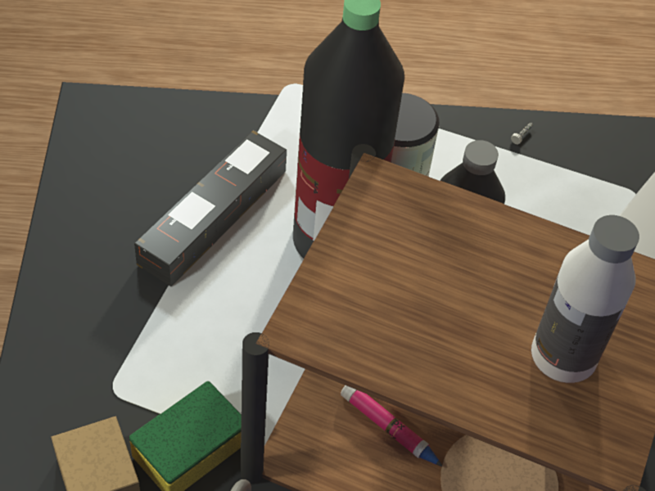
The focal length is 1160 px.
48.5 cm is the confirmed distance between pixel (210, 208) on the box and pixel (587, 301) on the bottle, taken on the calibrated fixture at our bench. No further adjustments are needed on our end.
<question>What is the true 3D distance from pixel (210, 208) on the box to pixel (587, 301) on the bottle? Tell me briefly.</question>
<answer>You said it's 48.5 cm.</answer>
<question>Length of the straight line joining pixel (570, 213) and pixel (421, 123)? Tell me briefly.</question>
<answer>20.5 cm</answer>
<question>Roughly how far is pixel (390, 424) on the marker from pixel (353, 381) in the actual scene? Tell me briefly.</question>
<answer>It comes to 20.9 cm.</answer>
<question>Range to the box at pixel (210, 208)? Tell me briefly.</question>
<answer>The depth is 115.3 cm.</answer>
